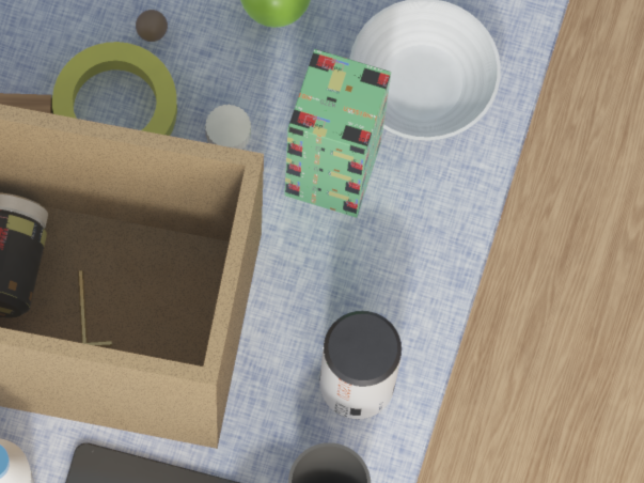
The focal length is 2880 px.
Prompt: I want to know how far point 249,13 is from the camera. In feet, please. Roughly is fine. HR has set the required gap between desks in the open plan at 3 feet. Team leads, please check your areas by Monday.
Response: 9

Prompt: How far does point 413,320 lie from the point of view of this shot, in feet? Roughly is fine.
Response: 8

